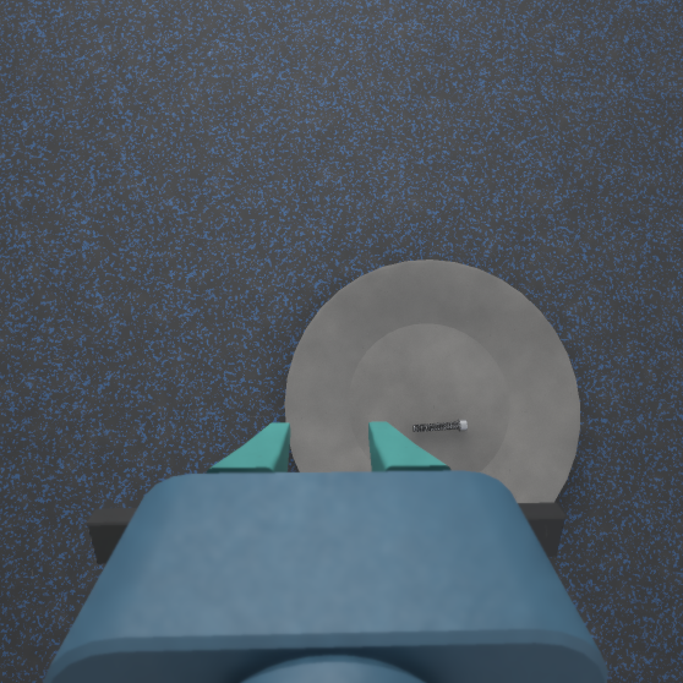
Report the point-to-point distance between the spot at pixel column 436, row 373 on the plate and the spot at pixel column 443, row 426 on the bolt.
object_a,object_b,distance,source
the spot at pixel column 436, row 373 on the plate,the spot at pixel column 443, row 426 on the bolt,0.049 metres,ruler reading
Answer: I'll go with the given 0.049 metres.
